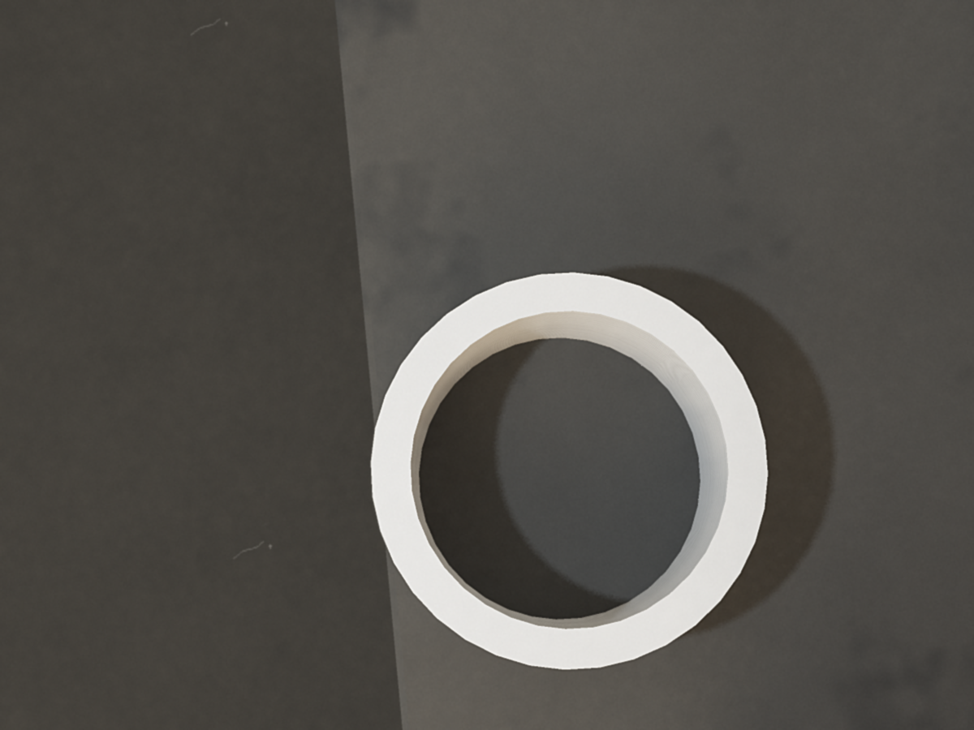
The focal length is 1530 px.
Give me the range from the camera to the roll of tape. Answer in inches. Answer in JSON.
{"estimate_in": 15}
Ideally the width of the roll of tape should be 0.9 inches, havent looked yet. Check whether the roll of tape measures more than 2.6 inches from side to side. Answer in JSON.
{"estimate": true}
